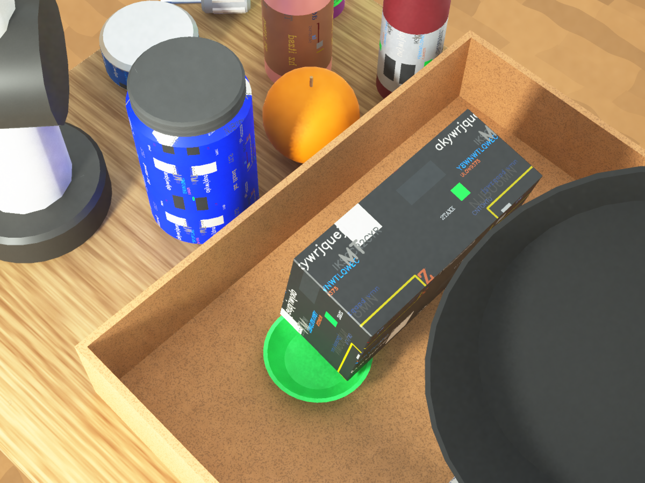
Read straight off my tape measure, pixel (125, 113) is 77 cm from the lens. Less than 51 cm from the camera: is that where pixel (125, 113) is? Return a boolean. False
